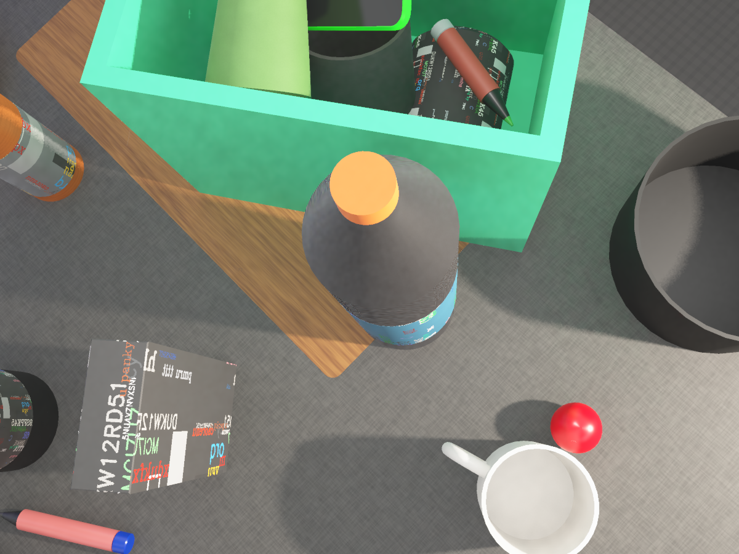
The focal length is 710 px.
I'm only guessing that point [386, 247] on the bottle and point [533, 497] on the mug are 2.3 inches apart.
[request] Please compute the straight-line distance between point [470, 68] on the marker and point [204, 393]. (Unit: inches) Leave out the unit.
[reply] 12.6
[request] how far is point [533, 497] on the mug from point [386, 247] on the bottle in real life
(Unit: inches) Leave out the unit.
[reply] 12.6
